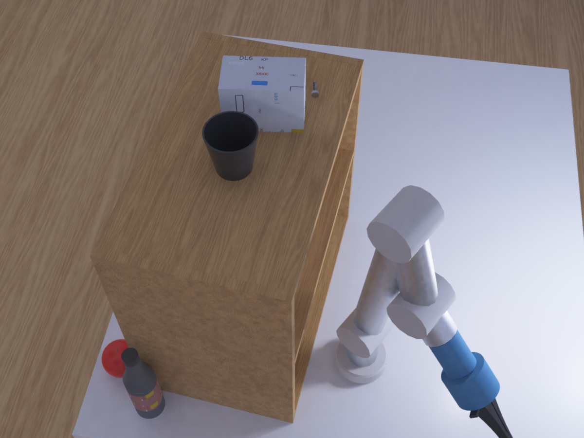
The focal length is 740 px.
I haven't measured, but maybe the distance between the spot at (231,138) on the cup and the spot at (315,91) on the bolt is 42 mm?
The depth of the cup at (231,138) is 1220 mm.
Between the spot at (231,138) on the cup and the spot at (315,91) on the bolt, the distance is 189 mm.
